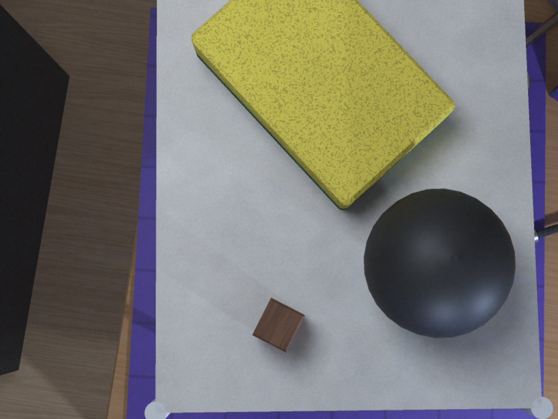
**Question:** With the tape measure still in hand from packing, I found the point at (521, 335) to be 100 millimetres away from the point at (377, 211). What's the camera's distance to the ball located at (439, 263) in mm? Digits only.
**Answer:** 364

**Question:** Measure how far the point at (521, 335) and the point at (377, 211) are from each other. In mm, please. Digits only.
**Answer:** 100

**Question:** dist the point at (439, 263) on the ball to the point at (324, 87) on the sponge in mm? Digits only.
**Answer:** 112

